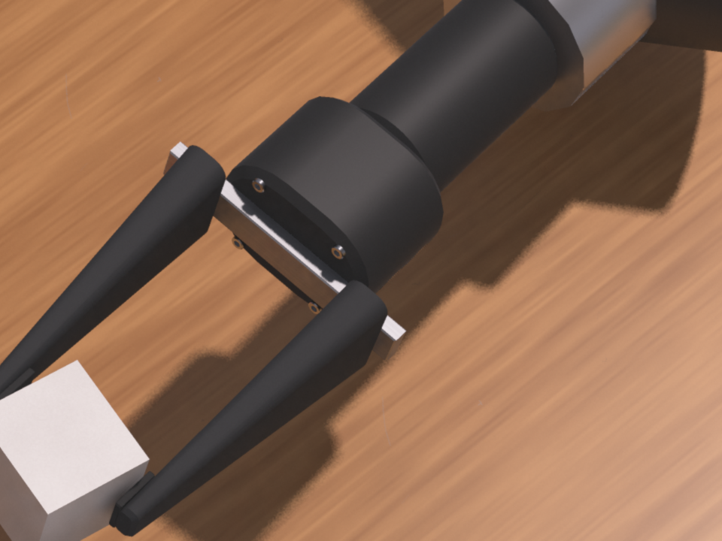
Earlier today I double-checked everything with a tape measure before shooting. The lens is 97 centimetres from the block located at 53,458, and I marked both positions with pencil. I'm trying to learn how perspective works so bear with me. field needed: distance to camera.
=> That's 97 centimetres.
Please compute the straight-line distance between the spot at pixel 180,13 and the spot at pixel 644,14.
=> 16.8 centimetres
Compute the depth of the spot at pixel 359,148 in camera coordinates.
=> The depth is 103.3 centimetres.
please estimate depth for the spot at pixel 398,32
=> Depth: 118.4 centimetres.
